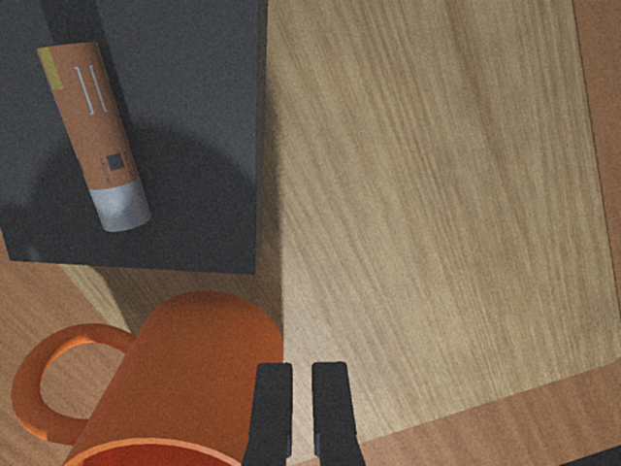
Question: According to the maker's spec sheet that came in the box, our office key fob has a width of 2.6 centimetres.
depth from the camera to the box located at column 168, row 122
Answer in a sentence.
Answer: Seen from the camera, the box located at column 168, row 122 lies at a depth of 15.2 centimetres.

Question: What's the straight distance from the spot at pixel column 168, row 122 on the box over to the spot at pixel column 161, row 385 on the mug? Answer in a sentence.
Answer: As the crow flies, the spot at pixel column 168, row 122 on the box to the spot at pixel column 161, row 385 on the mug is 10.5 centimetres.

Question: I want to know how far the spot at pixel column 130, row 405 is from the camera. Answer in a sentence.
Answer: Along the camera's viewing axis, the spot at pixel column 130, row 405 is 15.5 centimetres out.

